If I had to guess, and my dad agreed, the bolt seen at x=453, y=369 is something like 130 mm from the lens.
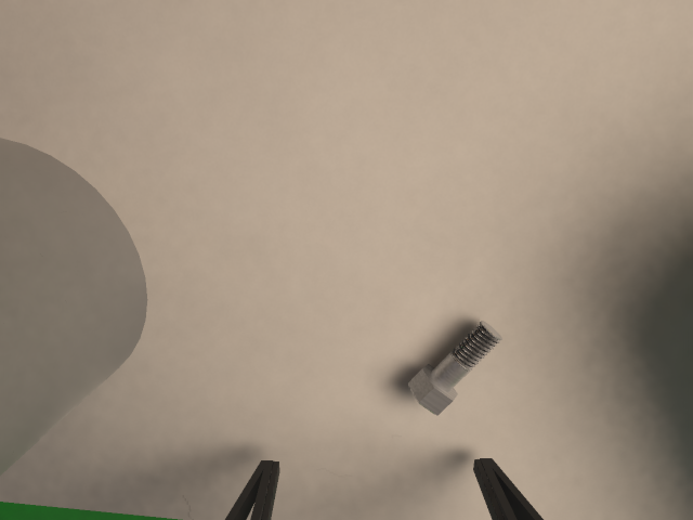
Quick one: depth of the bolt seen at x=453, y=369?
Estimated at 113 mm.
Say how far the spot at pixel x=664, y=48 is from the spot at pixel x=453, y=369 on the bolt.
approx 97 mm
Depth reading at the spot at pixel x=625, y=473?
It's roughly 132 mm from the lens.
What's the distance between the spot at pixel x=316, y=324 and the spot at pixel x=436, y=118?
Straight line: 70 mm.
